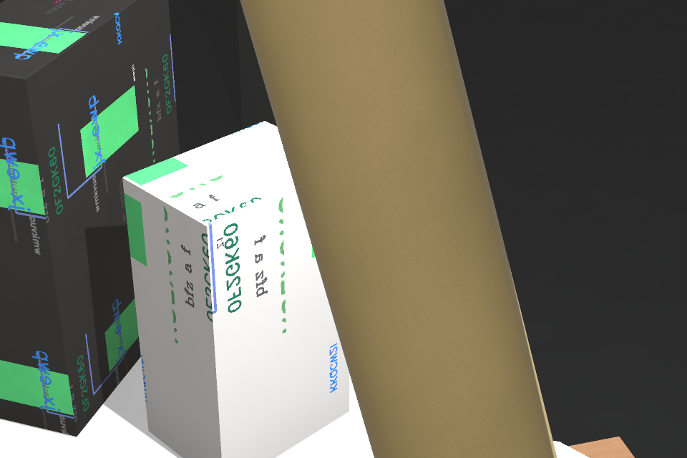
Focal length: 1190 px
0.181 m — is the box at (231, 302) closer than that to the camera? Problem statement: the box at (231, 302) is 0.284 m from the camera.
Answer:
no
